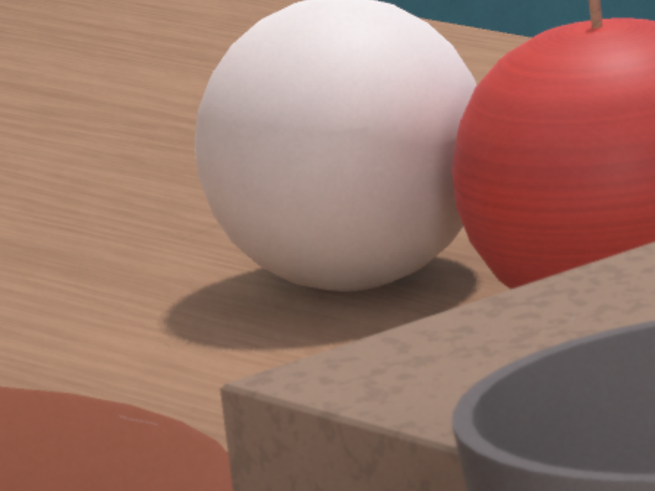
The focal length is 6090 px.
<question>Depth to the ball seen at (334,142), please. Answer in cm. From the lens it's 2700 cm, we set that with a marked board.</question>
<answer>That 2700 cm doesn't fit this picture. I'd estimate 135 cm.</answer>
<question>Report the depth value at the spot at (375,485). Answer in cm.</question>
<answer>100 cm</answer>
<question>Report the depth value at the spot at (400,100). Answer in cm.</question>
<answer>135 cm</answer>
